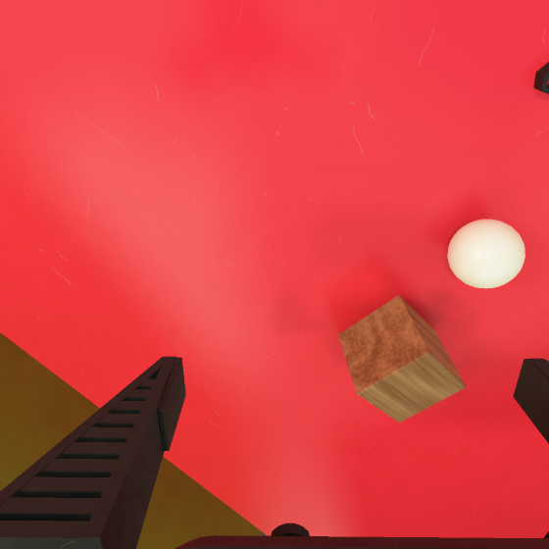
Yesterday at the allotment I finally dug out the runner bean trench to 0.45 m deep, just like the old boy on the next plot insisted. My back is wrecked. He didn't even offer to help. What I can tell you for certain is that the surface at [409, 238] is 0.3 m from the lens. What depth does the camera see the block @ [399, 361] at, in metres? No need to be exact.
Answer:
0.3
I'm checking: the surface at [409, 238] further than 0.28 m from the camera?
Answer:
yep
